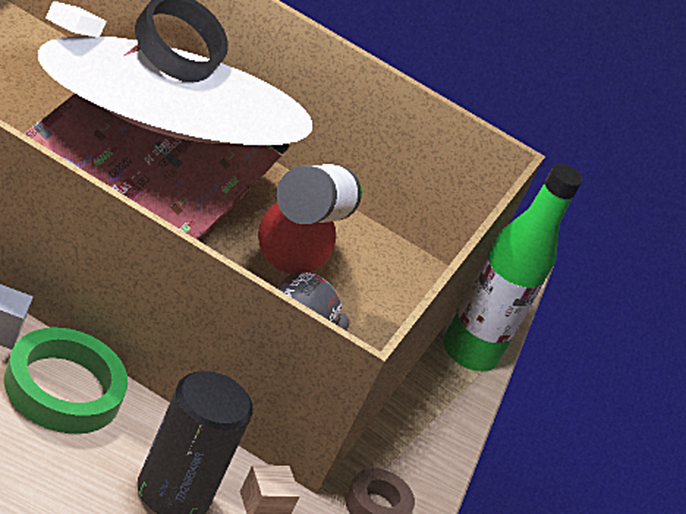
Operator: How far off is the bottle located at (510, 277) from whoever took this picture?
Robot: 192 cm
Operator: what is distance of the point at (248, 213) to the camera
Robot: 205 cm
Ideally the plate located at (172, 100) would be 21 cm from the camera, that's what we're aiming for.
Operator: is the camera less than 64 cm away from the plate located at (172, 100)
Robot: no
